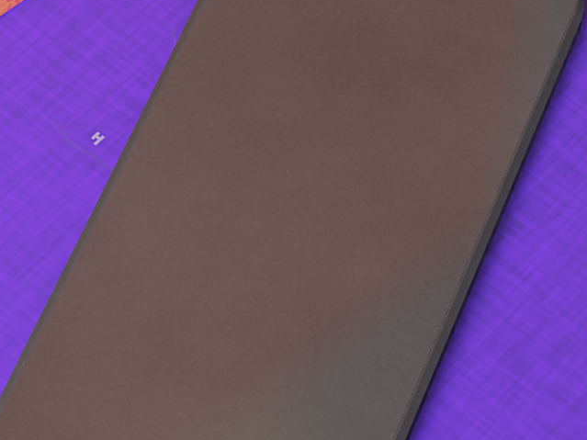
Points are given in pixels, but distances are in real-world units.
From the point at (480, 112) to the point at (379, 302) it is 50 mm.
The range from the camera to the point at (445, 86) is 656 mm.
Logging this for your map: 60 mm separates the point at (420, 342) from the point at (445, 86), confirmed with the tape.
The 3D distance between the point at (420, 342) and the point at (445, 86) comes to 60 mm.
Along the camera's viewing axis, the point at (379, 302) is 625 mm out.
